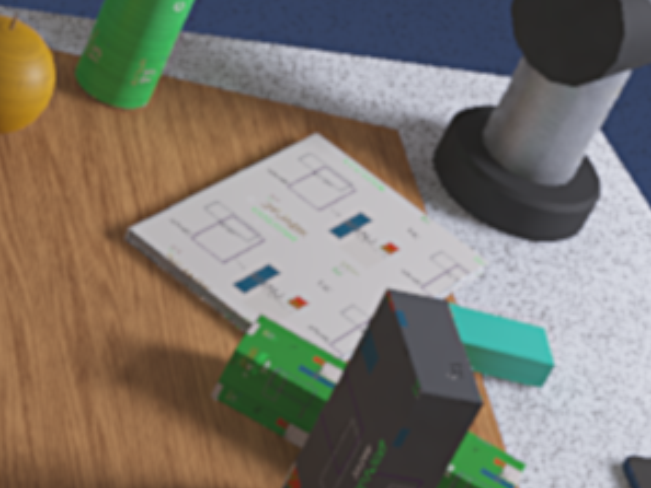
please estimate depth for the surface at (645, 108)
4.25m
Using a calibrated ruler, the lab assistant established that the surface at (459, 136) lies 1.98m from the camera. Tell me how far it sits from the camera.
1.98m
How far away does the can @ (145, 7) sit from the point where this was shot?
1.85m
